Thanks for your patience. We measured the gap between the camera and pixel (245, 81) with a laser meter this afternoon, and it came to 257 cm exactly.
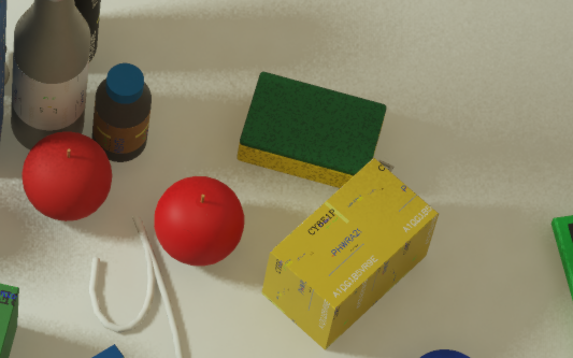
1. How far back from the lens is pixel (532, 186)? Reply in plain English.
The depth is 255 cm.
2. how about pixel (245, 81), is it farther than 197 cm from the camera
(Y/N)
Y.
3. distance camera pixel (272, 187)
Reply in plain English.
253 cm.
